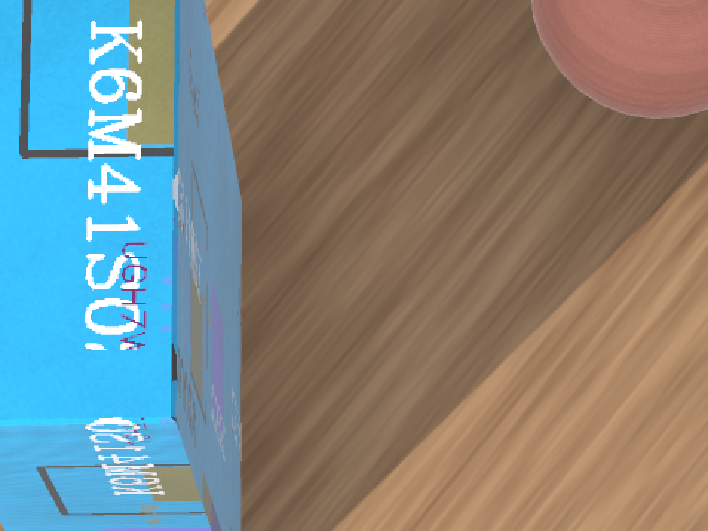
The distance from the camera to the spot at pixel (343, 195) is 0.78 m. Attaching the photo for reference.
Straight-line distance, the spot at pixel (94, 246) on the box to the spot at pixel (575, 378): 0.229 m.
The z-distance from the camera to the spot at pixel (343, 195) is 0.78 m.
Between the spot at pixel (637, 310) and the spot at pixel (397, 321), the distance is 0.061 m.
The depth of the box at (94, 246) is 0.563 m.
